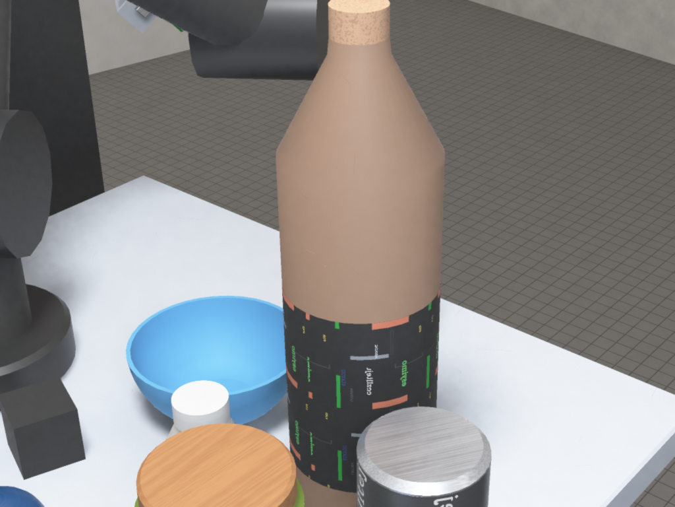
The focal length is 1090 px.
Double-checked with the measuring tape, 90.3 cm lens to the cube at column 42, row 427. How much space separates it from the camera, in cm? 90.3
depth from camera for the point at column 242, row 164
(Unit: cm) 408.8
